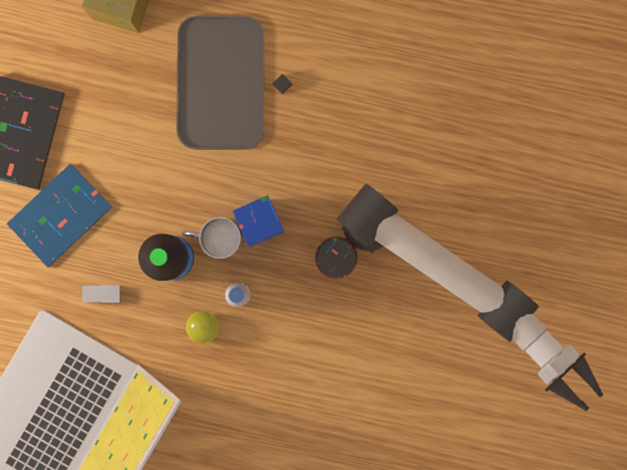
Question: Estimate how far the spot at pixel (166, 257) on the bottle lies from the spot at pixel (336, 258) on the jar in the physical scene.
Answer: about 0.35 m

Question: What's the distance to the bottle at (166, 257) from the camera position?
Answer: about 3 m

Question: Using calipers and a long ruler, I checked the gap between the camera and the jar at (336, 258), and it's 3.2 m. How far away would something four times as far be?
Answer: 12.8 m

